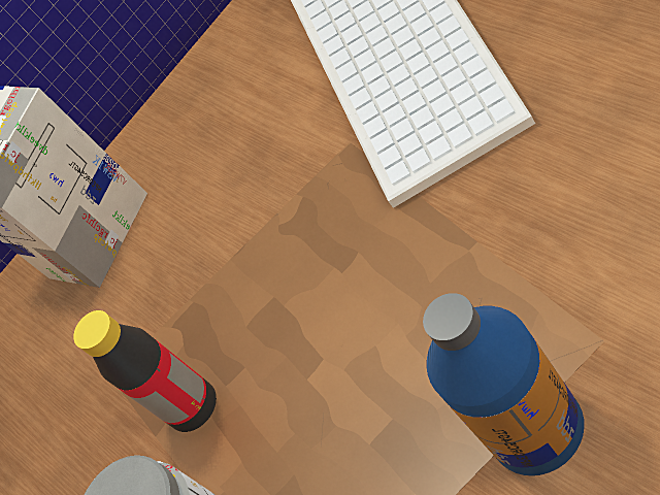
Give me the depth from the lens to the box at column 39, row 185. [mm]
965
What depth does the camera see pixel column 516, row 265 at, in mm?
850
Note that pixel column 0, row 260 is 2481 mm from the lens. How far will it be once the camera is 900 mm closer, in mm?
1581
